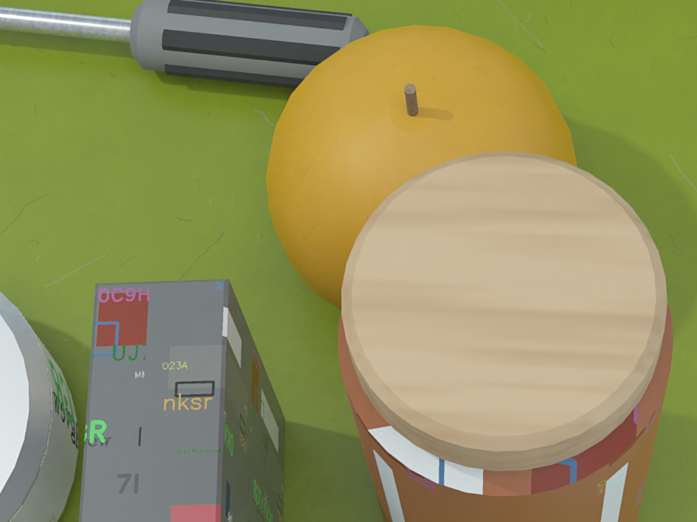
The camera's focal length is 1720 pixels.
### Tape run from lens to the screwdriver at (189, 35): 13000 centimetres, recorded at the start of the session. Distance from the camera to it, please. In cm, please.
13000 centimetres can't be right. It looks like about 45 centimetres.

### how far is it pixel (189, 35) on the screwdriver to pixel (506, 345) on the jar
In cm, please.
19.1 centimetres

